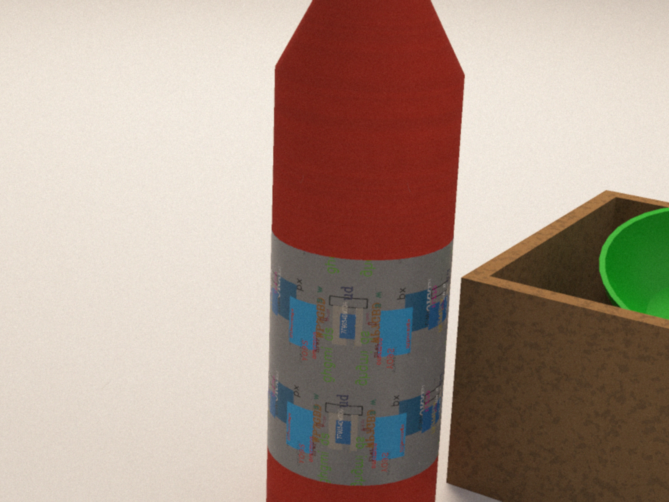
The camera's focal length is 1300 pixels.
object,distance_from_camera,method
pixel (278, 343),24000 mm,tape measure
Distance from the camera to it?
That 24000 mm doesn't fit this picture. I'd estimate 623 mm.

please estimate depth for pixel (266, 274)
Around 1002 mm

